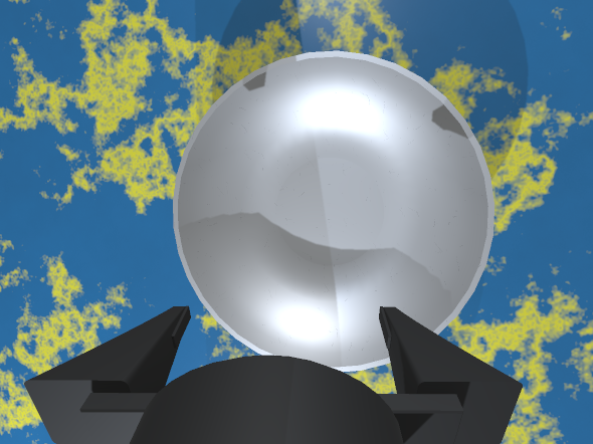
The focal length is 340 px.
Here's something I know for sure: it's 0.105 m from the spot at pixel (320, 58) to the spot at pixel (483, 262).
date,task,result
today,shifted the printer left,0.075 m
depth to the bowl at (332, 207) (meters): 0.171
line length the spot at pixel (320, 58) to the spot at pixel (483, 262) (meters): 0.105
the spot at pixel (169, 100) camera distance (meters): 0.185
